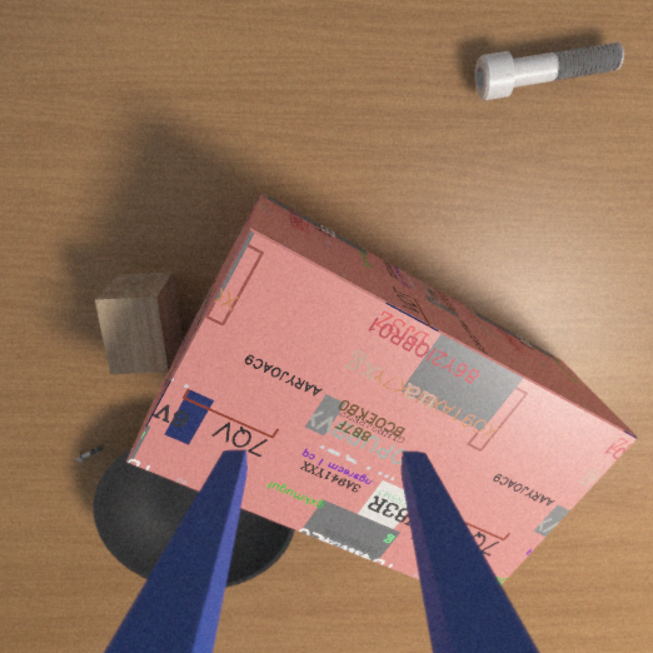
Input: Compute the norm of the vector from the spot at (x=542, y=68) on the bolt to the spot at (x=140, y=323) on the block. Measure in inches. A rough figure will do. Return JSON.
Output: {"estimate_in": 8}
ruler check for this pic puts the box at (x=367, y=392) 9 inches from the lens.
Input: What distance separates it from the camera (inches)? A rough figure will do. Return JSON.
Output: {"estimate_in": 9}
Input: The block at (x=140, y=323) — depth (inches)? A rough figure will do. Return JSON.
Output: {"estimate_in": 10}
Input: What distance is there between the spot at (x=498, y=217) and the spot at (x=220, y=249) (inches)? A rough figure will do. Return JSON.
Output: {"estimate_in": 6}
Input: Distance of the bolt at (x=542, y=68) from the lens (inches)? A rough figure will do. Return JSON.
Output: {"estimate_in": 9}
